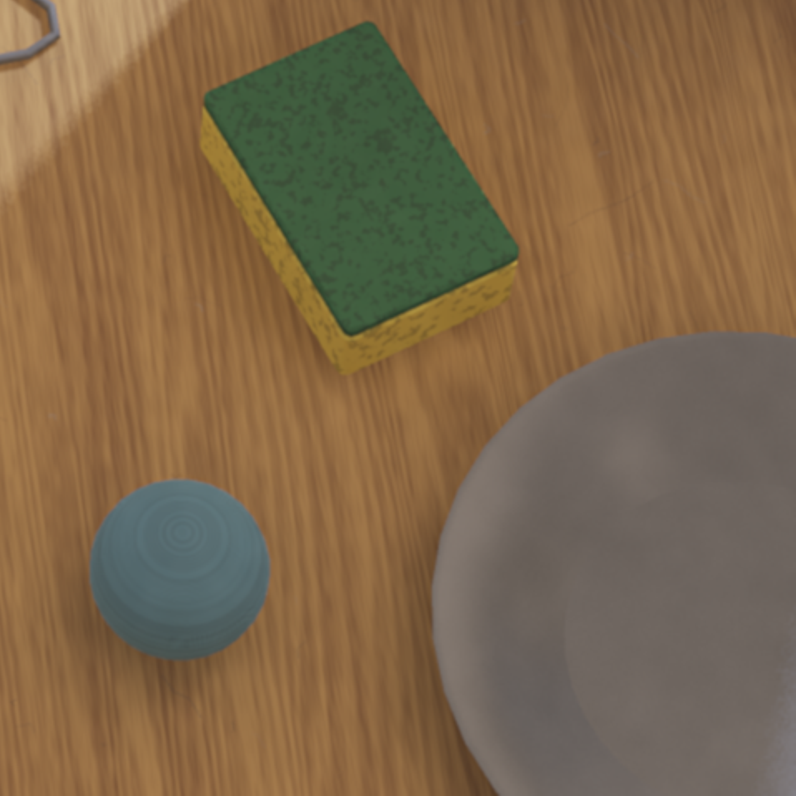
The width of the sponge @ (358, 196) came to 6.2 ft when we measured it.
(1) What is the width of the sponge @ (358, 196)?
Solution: That 6.2 ft doesn't fit this picture. I'd estimate 0.2 ft.
